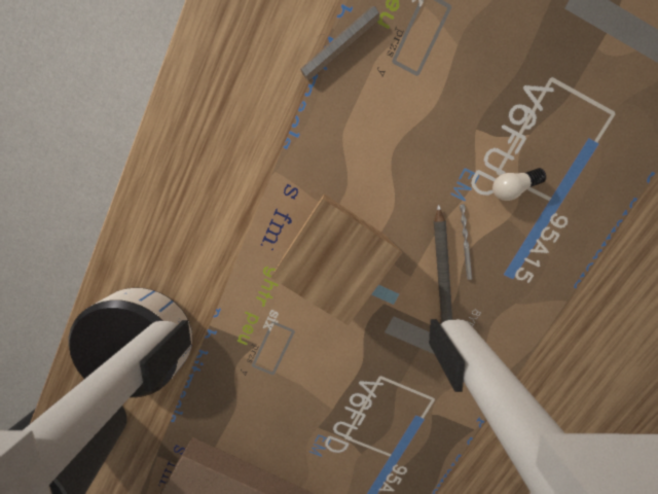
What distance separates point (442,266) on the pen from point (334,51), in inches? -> 7 in or so.
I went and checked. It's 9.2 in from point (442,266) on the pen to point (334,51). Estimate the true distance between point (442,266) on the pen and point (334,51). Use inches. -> It comes to 9.2 in.
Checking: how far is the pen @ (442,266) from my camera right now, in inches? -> It's 12.7 in away.
